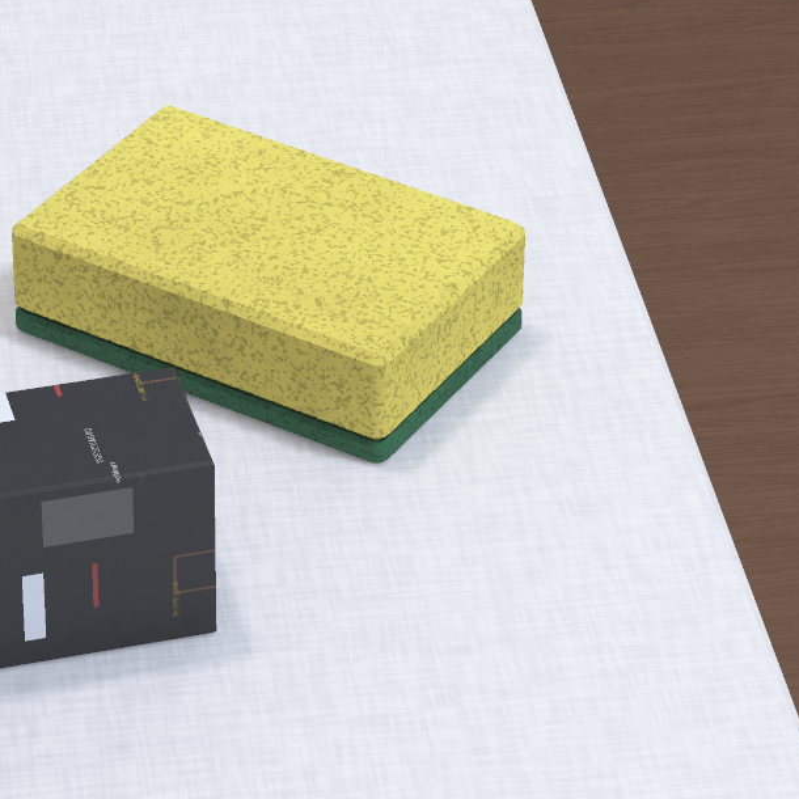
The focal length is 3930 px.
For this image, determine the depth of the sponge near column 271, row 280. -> Somewhere near 908 millimetres.
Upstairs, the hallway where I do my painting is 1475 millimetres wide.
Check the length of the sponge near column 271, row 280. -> close to 113 millimetres
